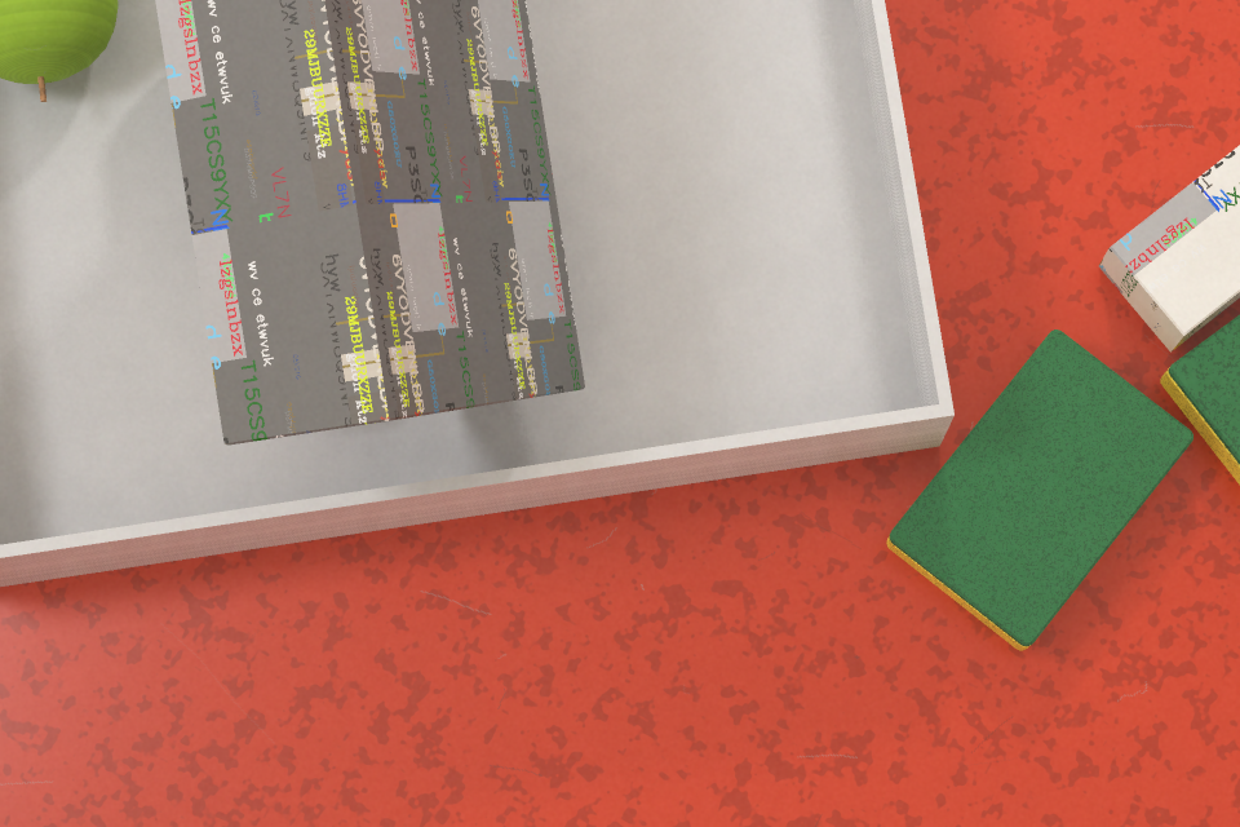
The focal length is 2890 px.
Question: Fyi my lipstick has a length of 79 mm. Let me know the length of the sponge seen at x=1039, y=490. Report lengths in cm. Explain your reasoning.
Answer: Distance from the camera ≈ 113.9 cm
Edge pixels: (953, 598), (1124, 380)
Span in pixels = √((1124 − 953)² + (598 − 380)²) = 277 px
Real span = distance from the camera × span in pixels ÷ focal length = 113.9 × 277 ÷ 2890 = 10.9 cm
